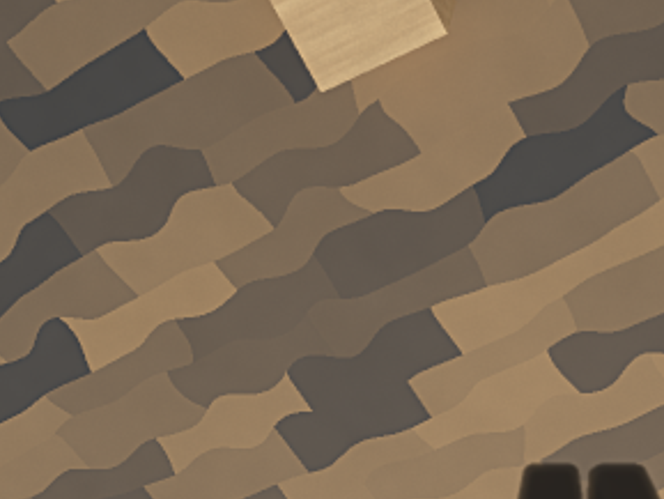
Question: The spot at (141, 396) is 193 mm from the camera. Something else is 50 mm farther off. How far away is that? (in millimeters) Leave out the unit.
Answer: 243

